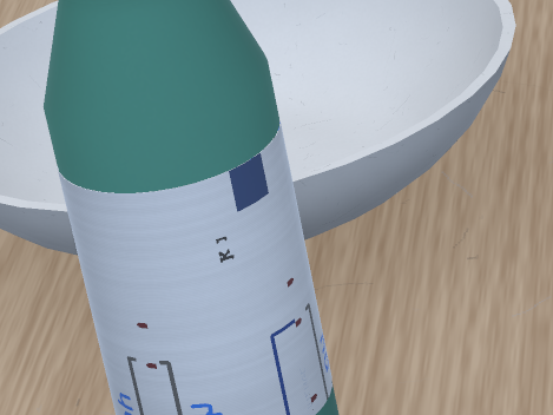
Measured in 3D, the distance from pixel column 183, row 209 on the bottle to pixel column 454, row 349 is 3.8 inches.
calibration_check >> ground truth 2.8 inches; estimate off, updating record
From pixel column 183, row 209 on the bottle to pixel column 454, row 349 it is 2.8 inches.
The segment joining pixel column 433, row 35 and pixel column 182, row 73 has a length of 5.6 inches.
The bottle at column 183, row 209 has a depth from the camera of 16 inches.
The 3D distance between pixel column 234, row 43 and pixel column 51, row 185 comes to 5.1 inches.
